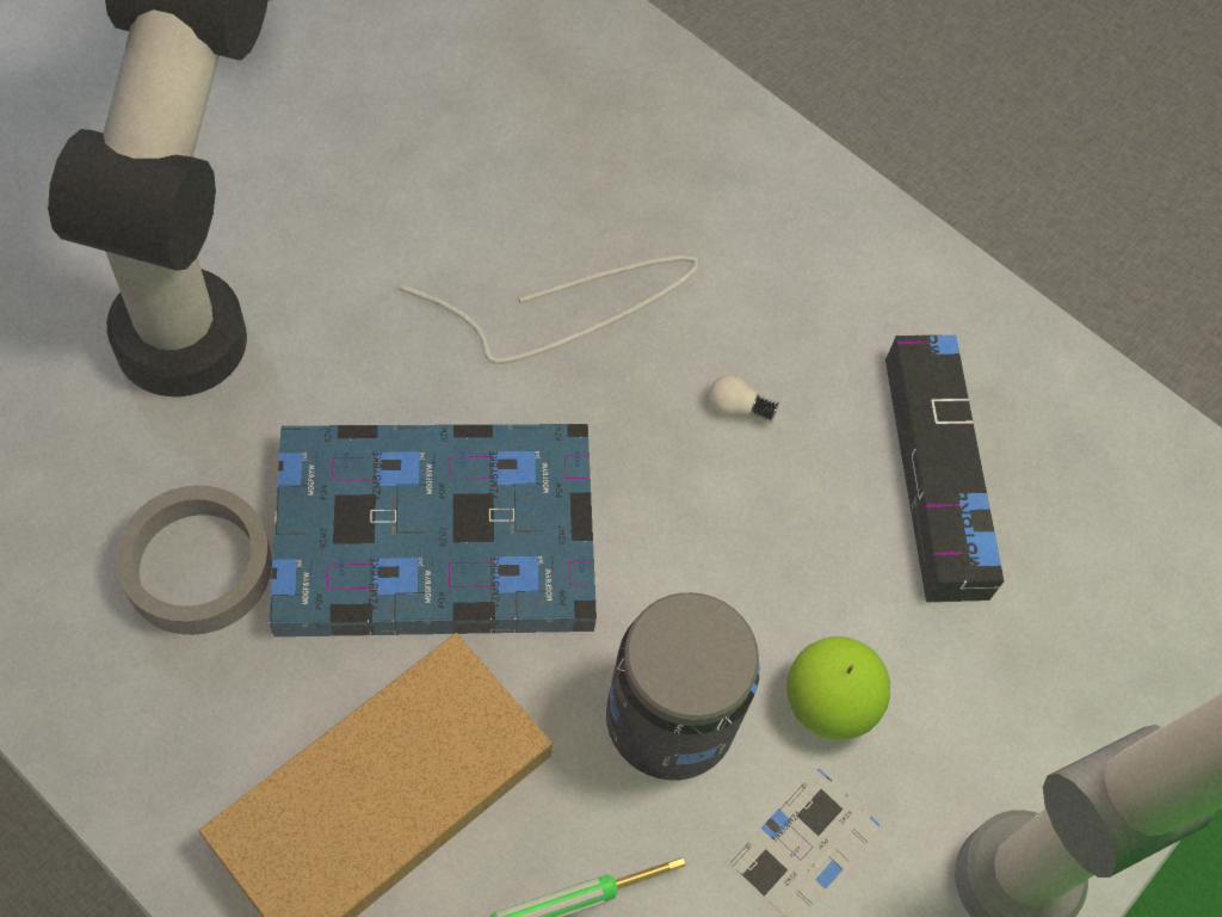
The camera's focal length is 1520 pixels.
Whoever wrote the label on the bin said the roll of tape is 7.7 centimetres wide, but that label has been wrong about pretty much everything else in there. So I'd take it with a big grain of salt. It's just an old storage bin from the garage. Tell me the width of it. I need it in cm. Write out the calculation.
Depth ≈ 98.8 cm
Edge pixels: (123, 588), (265, 531)
Size in pixels = √((265 - 123)² + (588 - 531)²) = 153 px
True size = depth · size in pixels / focal length = 98.8 · 153 / 1520 = 9.9 cm
